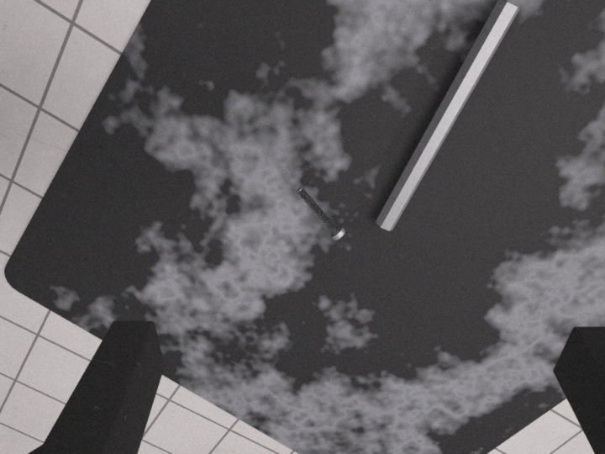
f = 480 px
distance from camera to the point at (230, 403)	22.7 centimeters
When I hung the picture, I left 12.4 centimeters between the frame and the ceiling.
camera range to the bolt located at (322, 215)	17.7 centimeters
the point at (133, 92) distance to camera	16.5 centimeters
